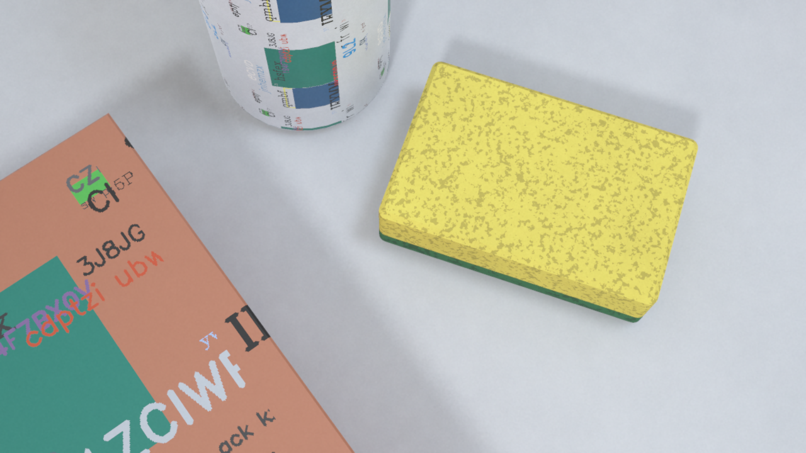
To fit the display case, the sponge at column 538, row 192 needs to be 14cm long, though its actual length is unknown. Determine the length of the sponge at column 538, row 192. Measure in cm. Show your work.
Distance from the camera ≈ 36.2 cm
Edge pixels: (402, 146), (674, 235)
Apparent span = √((674 − 402)² + (235 − 146)²) = 286 px
Focal length ≈ 1040 px
True span = distance from the camera × apparent span / focal length = 36.2 × 286 / 1040 = 10.0 cm
